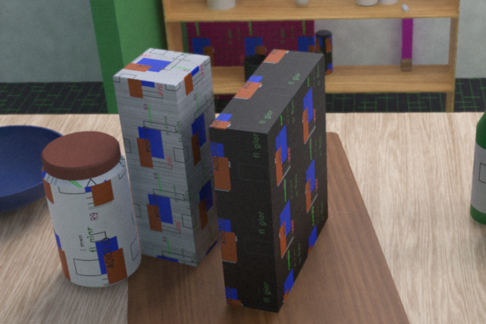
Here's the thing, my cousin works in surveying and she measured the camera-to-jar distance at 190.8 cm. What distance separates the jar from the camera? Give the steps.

Distance from the camera ~ 190.8 cm (from the question)
No estimate is needed, so the answer is 190.8 cm.
